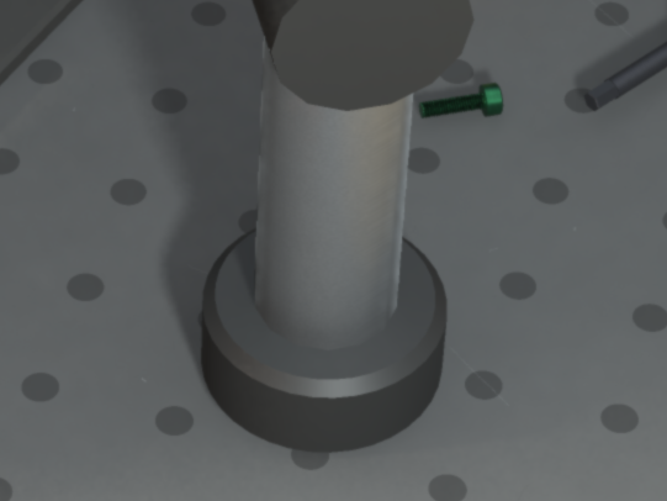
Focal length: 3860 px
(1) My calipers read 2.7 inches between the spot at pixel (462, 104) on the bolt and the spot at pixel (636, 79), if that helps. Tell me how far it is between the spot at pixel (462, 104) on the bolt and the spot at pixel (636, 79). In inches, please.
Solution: 2.7 inches
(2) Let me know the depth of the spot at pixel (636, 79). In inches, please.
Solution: 59.1 inches
